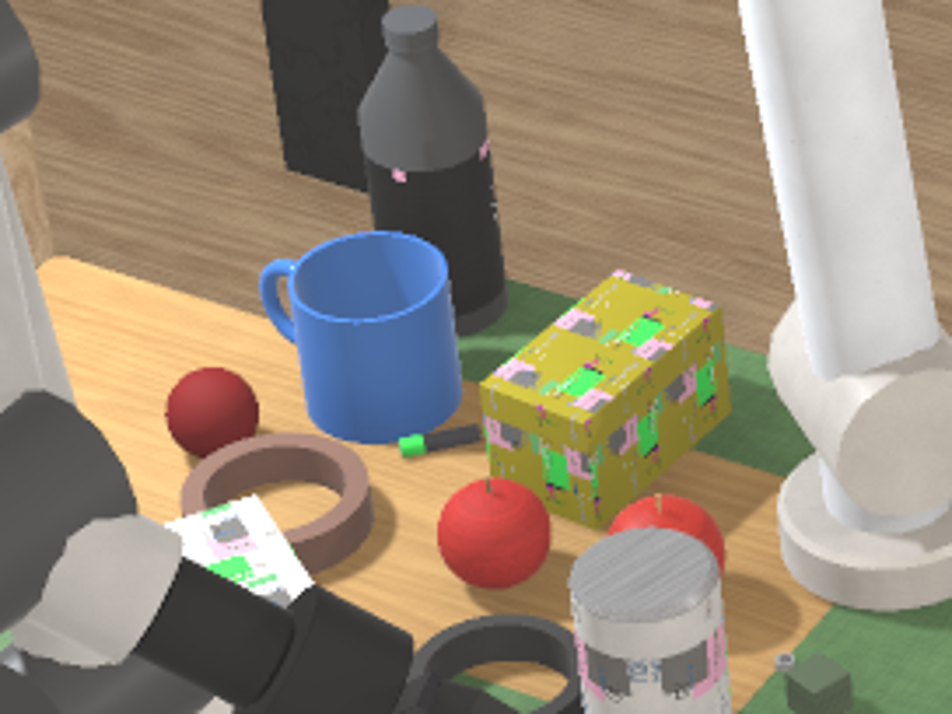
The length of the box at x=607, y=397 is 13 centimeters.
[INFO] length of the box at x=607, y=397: 13 centimeters
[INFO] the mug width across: 8 centimeters
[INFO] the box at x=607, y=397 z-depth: 236 centimeters
